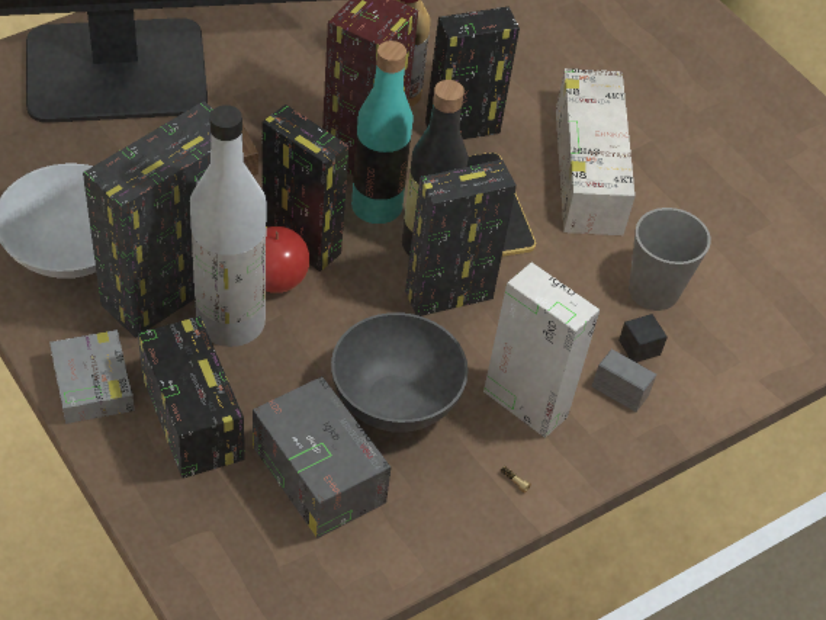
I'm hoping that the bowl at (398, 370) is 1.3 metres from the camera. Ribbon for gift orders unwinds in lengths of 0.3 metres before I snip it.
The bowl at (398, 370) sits 1.6 metres from the camera.
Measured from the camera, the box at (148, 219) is 1.5 metres away.
